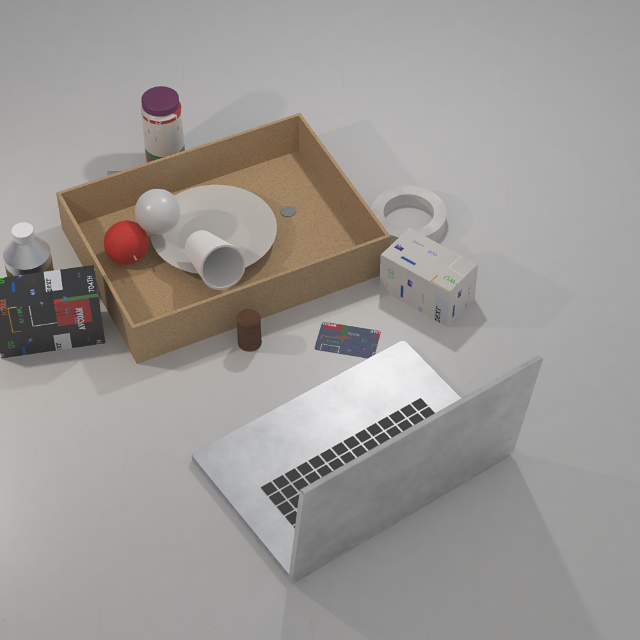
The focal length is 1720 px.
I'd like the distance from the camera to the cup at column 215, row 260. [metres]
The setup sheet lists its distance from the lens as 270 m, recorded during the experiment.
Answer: I think there's been a mix-up: it looks like 2.51 m, not 270 m.
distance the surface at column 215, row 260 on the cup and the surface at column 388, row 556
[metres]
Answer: Approx. 0.56 m
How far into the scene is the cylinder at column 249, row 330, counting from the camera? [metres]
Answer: Approx. 2.39 m
